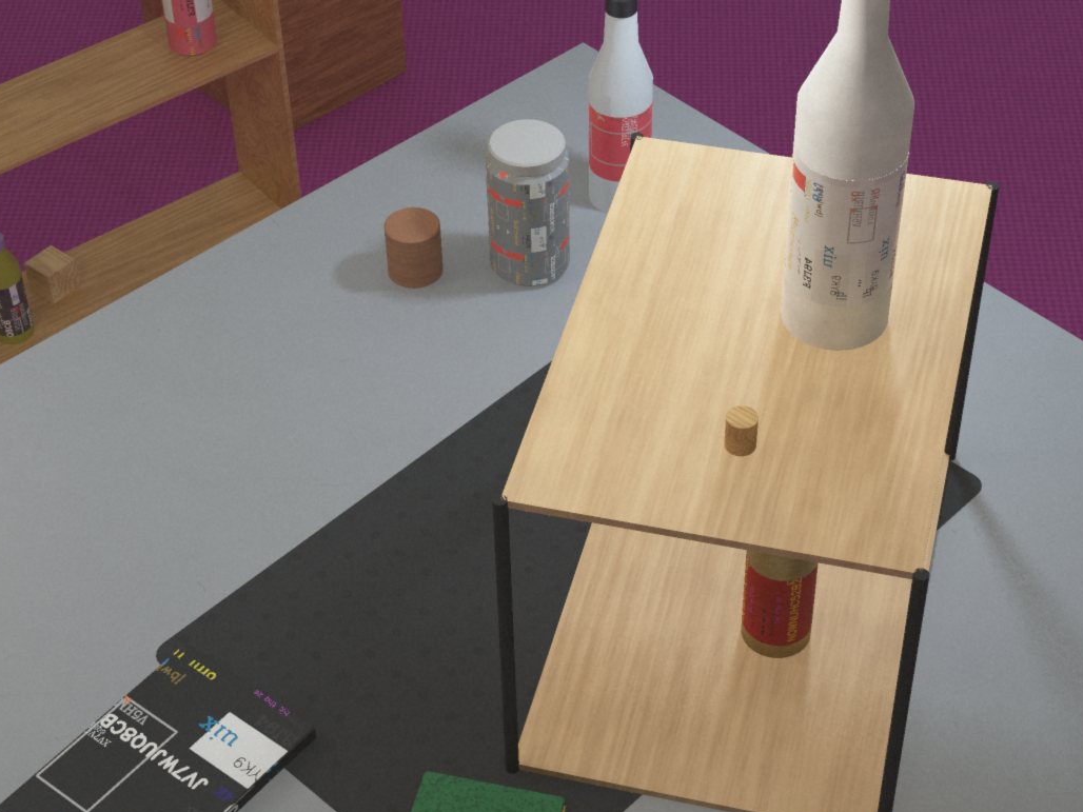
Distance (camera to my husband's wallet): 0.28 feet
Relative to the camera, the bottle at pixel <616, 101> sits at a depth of 6.6 feet.
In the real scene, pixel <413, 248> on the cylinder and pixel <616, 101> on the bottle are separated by 0.8 feet, point to point.
